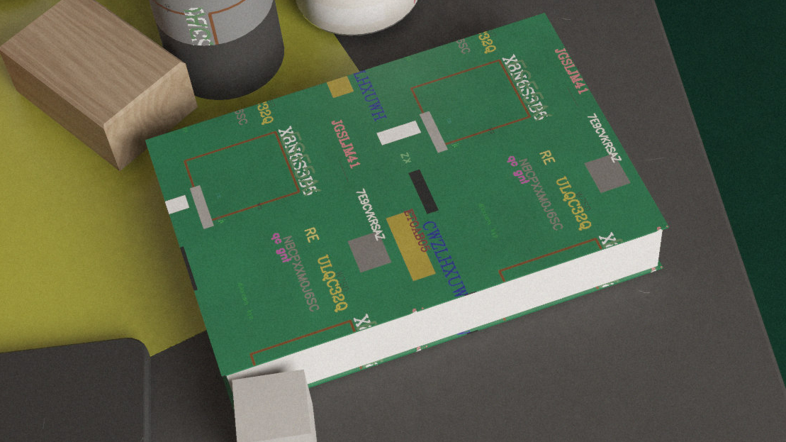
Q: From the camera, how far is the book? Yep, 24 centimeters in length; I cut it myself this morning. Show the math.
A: Actual size: about 24.0 cm (given)
Edge pixels: (189, 276), (615, 135)
Size in pixels = sqrt((615 - 189)^2 + (276 - 135)^2) = 449 px
Focal length: about 1440 px
Distance = focal length * actual size / size in pixels = 1440 * 24.0 / 449 = 77.0 cm
